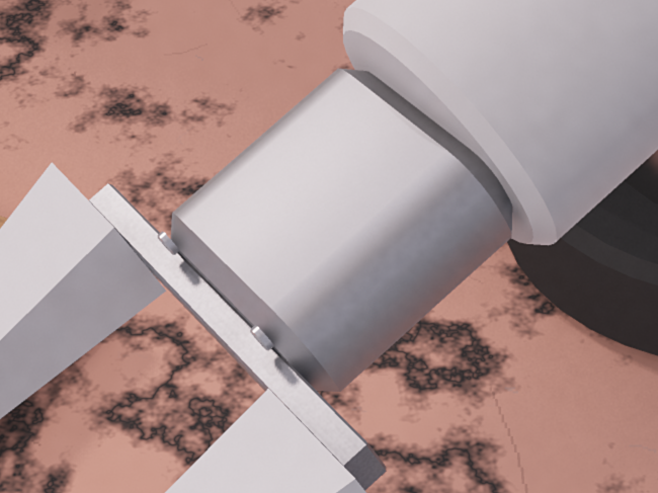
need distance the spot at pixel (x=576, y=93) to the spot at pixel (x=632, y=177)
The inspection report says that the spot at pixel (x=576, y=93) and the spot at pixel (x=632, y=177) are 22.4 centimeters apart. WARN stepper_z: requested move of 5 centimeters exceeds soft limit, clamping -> I get 22.4 centimeters.
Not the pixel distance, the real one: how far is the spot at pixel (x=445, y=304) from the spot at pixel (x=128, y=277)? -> Straight line: 21.2 centimeters.
